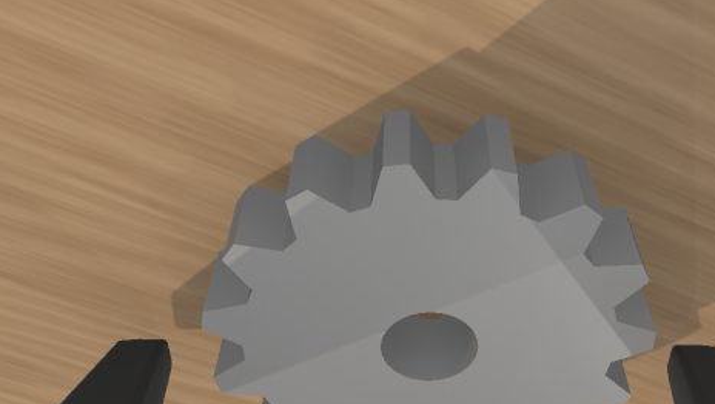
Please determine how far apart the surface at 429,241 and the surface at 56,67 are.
5 centimetres
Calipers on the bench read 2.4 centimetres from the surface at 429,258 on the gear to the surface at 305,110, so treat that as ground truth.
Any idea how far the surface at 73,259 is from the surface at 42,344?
1.9 centimetres
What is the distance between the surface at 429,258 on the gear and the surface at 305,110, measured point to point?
2.4 centimetres
